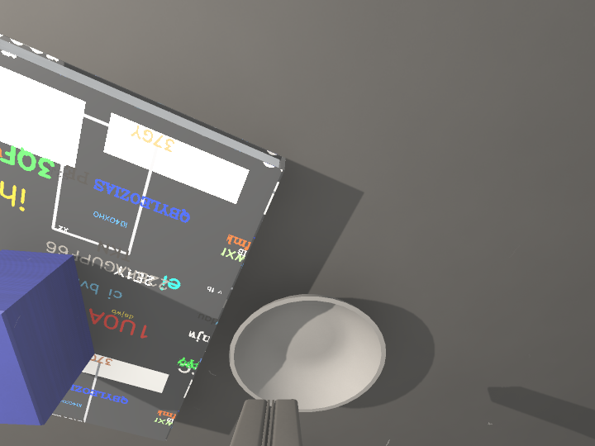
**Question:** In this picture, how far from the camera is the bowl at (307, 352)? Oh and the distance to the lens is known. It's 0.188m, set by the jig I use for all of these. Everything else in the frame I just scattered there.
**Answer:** 0.188m.

